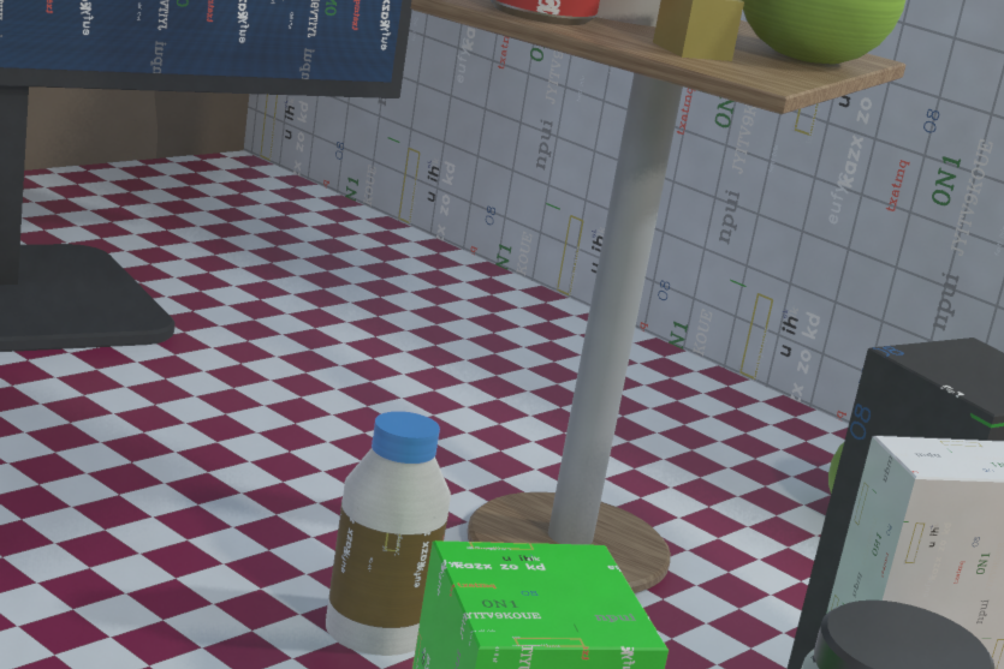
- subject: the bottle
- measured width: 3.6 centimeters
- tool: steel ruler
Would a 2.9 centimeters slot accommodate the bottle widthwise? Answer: no
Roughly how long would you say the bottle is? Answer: about 8.8 centimeters
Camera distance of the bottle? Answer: about 62.4 centimeters
